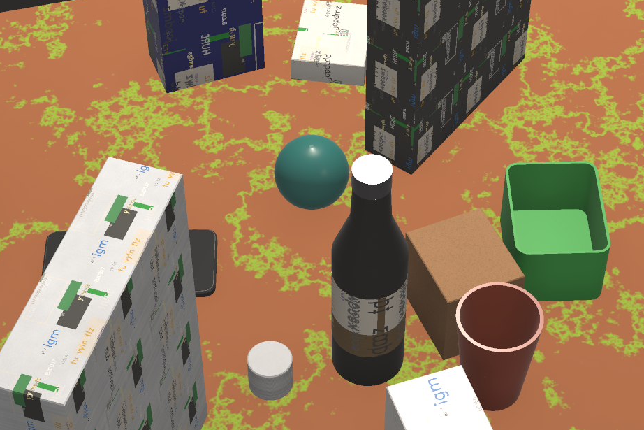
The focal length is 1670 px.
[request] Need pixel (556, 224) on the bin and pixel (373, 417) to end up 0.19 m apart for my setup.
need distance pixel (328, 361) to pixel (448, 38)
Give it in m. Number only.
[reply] 0.3
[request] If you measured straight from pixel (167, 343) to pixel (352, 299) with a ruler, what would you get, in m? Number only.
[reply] 0.17
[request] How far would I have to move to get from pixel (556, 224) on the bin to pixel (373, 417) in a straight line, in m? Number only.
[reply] 0.26
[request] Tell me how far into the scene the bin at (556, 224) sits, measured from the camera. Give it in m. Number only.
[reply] 1.49
